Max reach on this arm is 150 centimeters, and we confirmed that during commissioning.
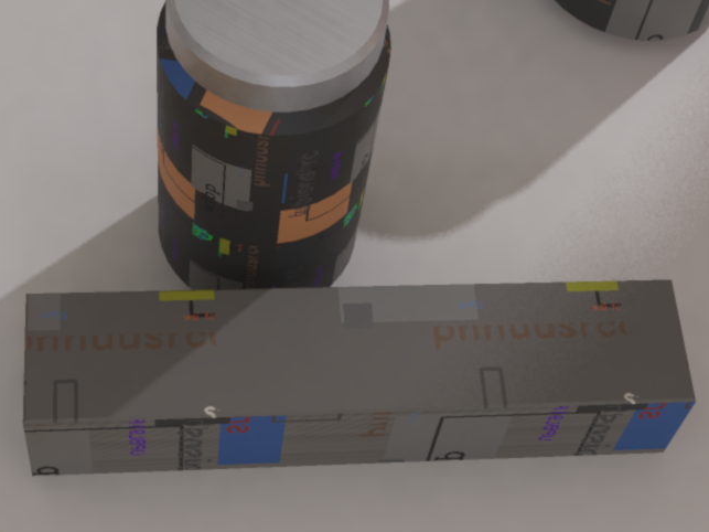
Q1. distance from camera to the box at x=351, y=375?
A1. around 47.2 centimeters

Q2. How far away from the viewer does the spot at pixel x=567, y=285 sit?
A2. around 49.4 centimeters

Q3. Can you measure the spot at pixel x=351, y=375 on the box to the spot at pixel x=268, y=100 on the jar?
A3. around 9.1 centimeters

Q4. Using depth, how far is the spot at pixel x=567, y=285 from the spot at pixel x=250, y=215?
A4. around 9.9 centimeters

